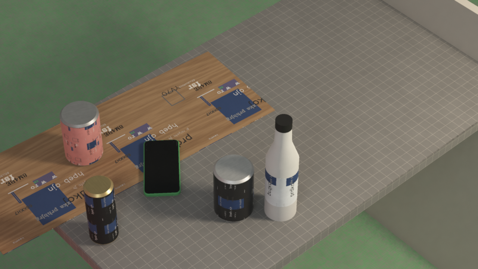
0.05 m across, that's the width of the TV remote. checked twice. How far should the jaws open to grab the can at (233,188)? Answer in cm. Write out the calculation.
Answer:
Distance from the camera ≈ 206.8 cm
Endpoints: (213, 188), (253, 188)
Span in the image = 253 − 213 = 40 px
Focal length ≈ 1150 px
Real span = distance from the camera × span in the image ÷ focal length = 206.8 × 40 ÷ 1150 = 7.2 cm
